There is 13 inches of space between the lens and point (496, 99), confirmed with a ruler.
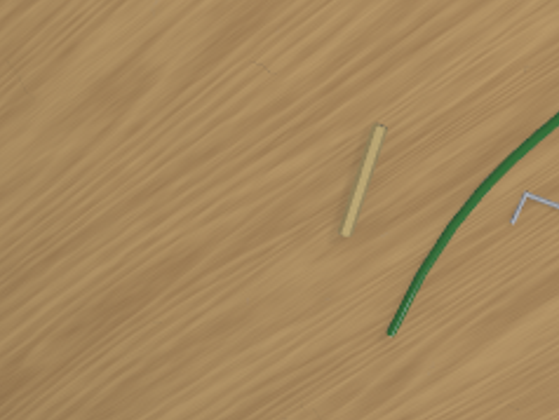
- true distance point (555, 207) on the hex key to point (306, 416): 8 inches
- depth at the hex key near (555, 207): 13 inches
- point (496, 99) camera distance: 13 inches
